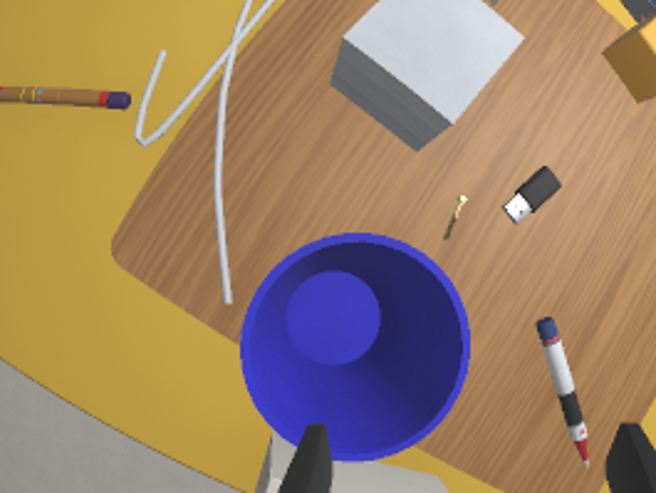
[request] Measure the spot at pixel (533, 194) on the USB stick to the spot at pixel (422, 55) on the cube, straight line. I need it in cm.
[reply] 10.4
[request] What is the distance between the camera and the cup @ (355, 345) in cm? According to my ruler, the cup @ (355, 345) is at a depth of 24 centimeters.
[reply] 24
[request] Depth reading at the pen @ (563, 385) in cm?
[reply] 24.3
